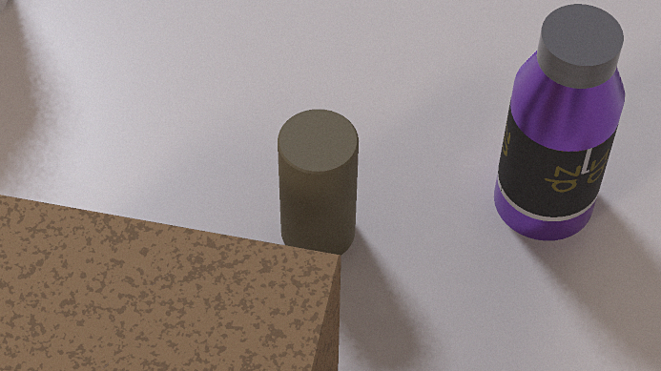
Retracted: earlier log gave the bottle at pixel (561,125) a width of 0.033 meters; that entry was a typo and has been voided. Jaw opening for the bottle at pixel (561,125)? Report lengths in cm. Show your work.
Depth ≈ 54.0 cm
Edge pixels: (508, 108), (614, 135)
Apparent size = √((614 − 508)² + (135 − 108)²) = 109 px
Focal length ≈ 1400 px
True size = depth × apparent size ÷ focal length = 54.0 × 109 ÷ 1400 = 4.2 cm
